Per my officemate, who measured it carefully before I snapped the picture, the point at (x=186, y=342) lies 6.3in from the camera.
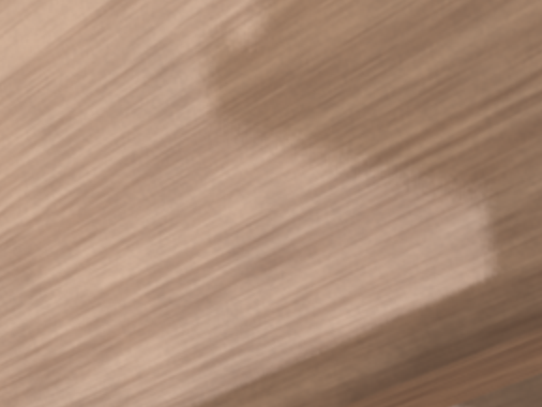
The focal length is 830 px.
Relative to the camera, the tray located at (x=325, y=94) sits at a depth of 5.4in.
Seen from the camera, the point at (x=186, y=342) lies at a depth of 6.3in.
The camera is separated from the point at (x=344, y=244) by 5.6in.
